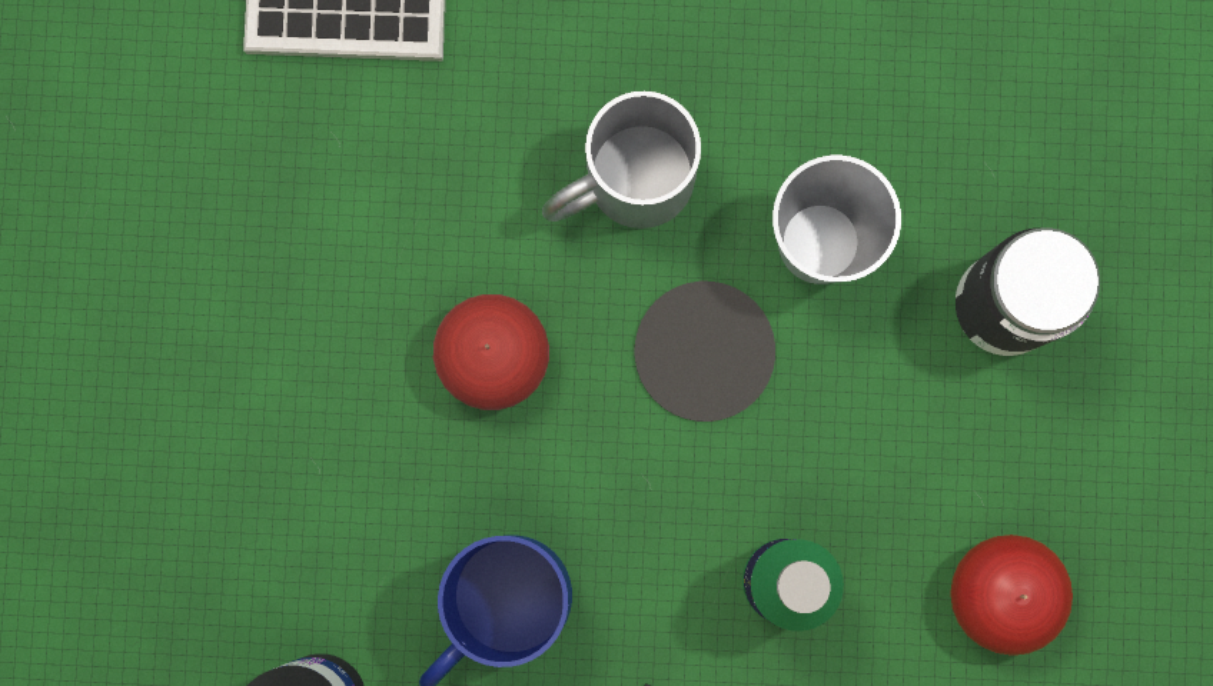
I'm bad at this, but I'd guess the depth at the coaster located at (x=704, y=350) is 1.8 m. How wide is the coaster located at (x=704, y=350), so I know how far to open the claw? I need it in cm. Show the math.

Distance ≈ 133.7 cm
Edge pixels: (635, 351), (774, 351)
Size in the image = 774 - 635 = 139 px
Focal length ≈ 2060 px
True size = distance * size in the image / focal length = 133.7 * 139 / 2060 = 9.0 cm
